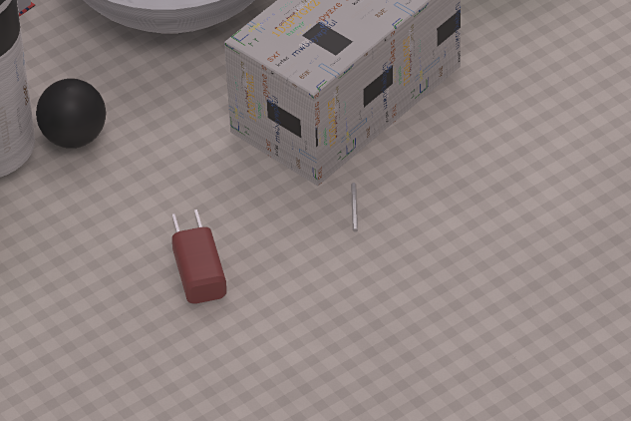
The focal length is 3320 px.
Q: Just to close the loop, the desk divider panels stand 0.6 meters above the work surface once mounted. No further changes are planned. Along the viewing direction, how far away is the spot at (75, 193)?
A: approximately 1.88 meters
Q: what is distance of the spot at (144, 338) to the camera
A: approximately 1.8 meters
